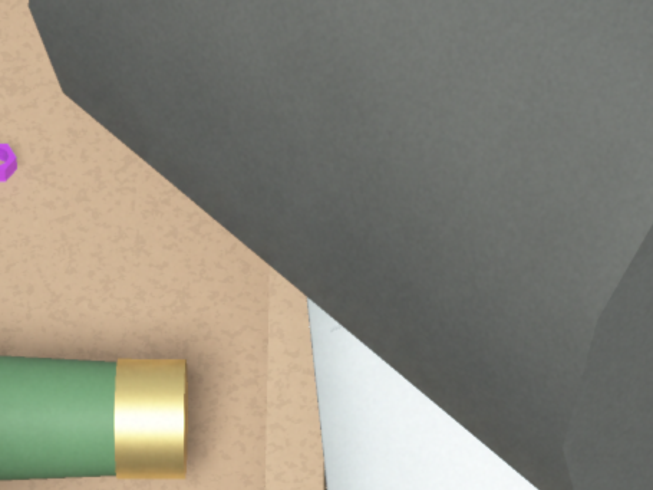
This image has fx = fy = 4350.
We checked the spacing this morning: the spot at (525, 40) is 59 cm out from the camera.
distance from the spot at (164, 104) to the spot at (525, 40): 6.9 cm.
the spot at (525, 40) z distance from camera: 59 cm.
